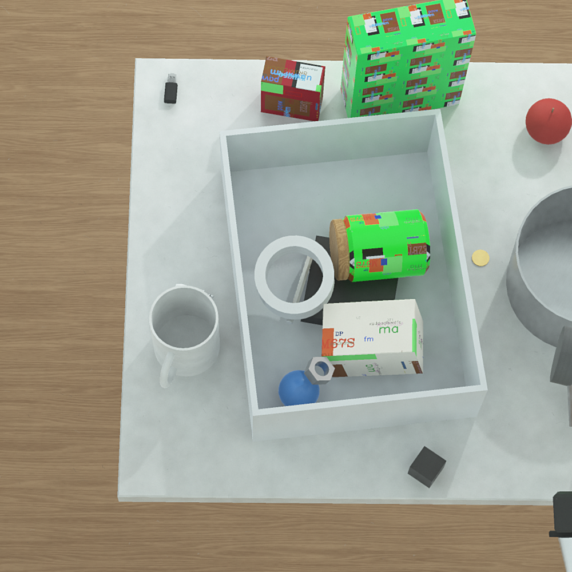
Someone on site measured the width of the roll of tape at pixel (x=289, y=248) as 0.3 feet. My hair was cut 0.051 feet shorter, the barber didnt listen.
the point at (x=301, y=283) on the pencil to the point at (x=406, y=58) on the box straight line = 1 foot
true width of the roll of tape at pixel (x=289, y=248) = 0.3 feet
